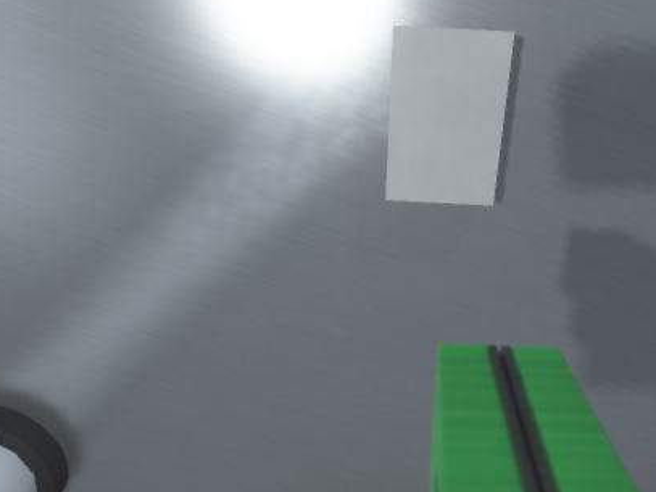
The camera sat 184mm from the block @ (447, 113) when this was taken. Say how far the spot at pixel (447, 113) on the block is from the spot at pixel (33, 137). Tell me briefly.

Straight line: 153mm.

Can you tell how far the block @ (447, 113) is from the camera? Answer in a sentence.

No need to estimate: it's 184mm.

